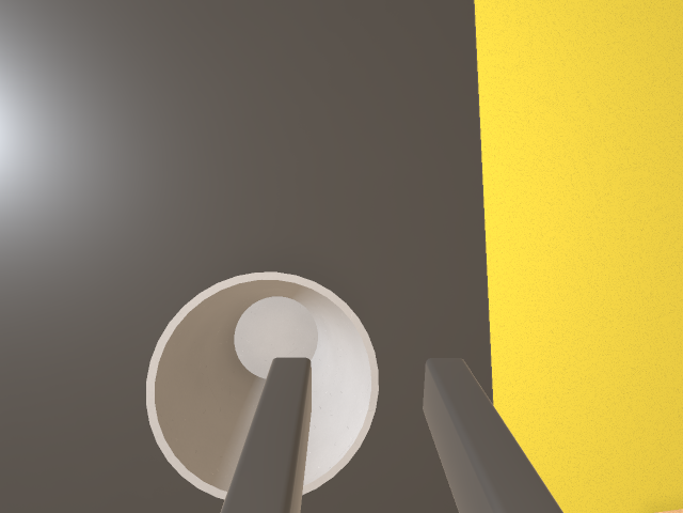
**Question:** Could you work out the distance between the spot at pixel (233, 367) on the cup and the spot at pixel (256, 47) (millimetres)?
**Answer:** 216 mm

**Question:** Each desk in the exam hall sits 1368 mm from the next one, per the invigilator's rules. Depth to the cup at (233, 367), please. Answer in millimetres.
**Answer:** 233 mm

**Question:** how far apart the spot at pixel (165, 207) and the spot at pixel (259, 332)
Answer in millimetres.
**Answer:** 104 mm

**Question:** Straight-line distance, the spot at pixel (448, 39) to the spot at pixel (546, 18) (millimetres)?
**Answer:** 1220 mm

